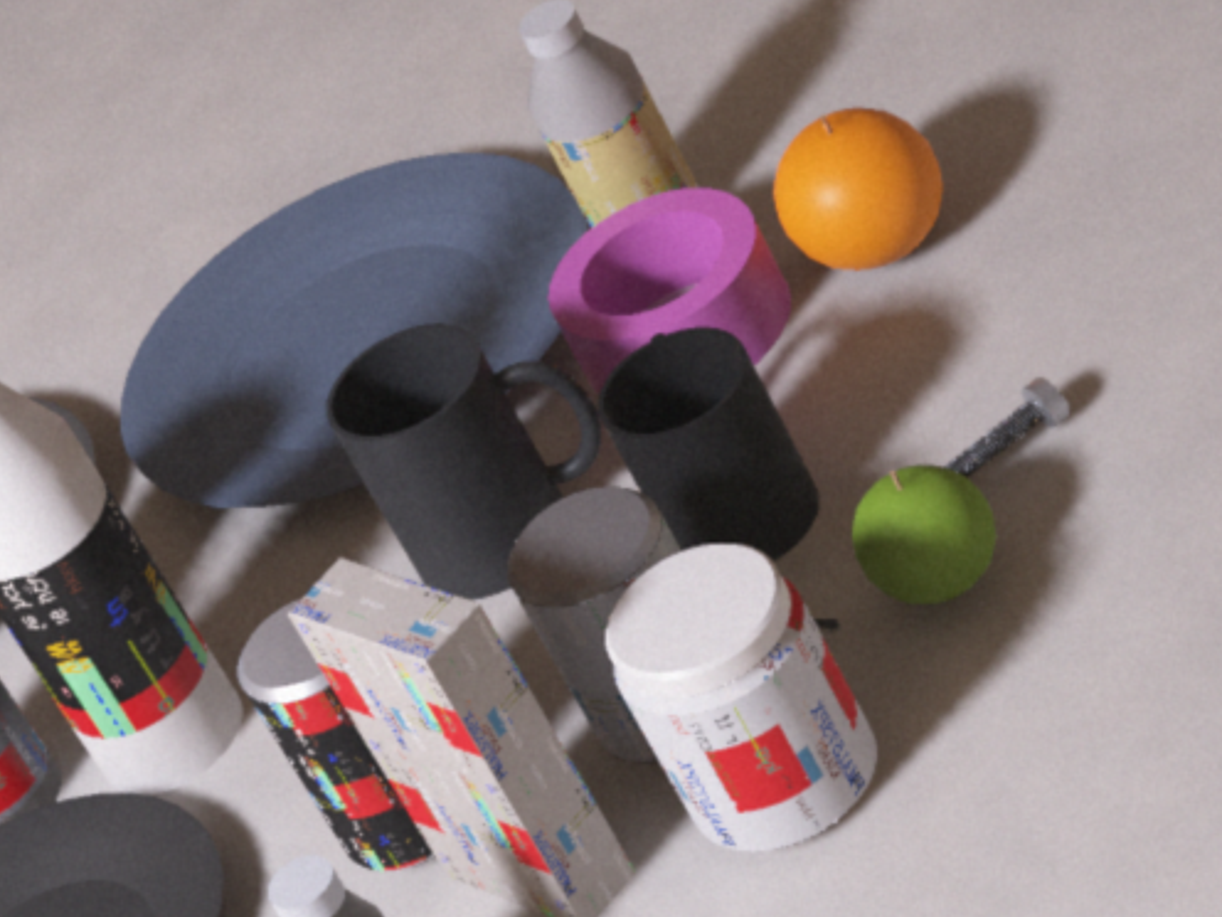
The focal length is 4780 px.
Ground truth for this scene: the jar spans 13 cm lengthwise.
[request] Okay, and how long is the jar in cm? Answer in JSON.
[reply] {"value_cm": 13}
